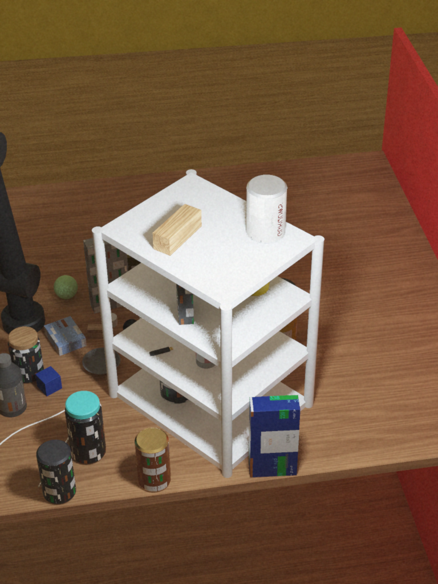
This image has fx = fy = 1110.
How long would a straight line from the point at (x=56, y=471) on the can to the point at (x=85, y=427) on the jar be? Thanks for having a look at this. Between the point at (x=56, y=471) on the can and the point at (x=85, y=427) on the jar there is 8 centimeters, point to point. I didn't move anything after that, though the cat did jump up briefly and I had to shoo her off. 8 centimeters
